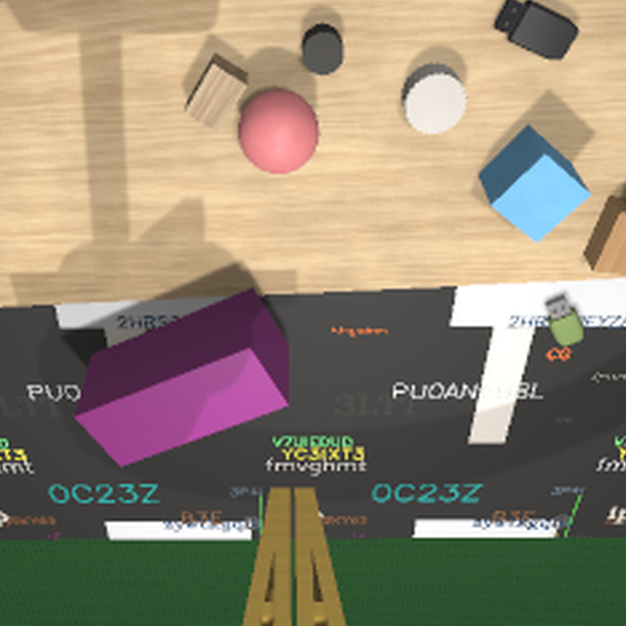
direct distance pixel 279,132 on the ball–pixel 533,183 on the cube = 5 inches.
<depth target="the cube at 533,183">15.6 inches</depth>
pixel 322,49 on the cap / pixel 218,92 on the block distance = 2.1 inches.
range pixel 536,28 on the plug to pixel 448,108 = 2 inches.
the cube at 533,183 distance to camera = 15.6 inches.
